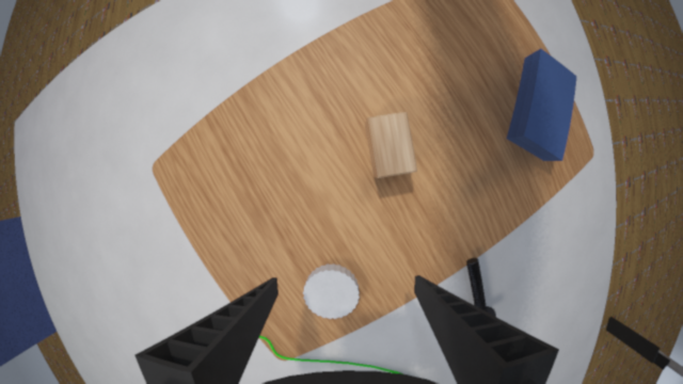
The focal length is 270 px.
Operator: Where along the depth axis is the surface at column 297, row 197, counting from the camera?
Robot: Roughly 228 millimetres.
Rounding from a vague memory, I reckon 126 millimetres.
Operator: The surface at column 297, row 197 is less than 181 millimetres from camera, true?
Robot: No.
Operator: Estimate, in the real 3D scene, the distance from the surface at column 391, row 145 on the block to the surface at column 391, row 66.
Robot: Roughly 83 millimetres.
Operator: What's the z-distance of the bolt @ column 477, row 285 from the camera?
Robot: Roughly 210 millimetres.
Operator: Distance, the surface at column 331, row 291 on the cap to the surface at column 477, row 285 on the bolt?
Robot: Roughly 131 millimetres.
